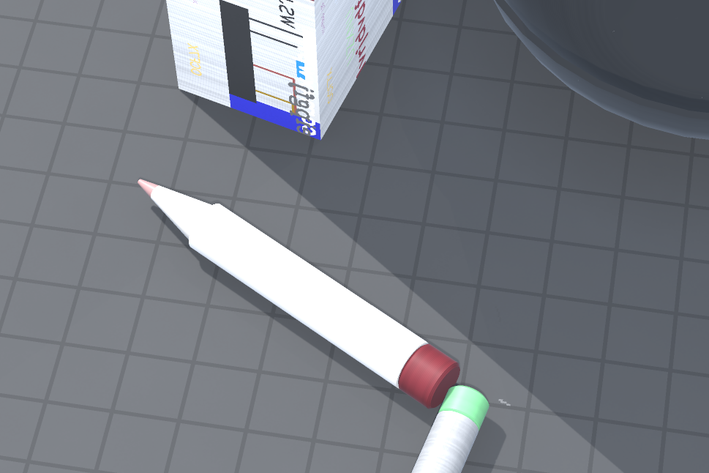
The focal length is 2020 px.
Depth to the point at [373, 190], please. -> Looks like 73.6 cm.
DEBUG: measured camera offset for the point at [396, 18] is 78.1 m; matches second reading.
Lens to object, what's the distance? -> 78.1 m can't be right. It looks like about 78.1 cm.
